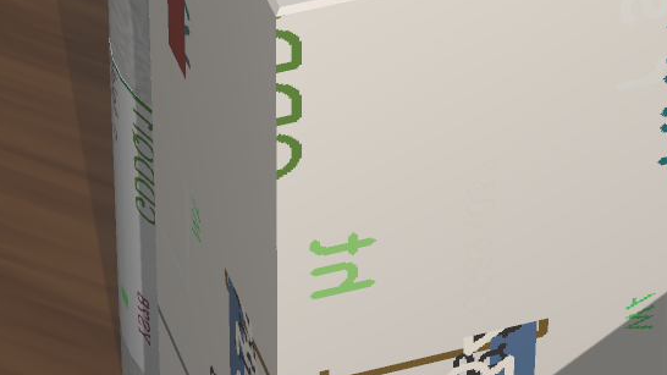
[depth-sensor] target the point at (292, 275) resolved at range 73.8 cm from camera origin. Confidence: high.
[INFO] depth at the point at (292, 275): 73.8 cm.
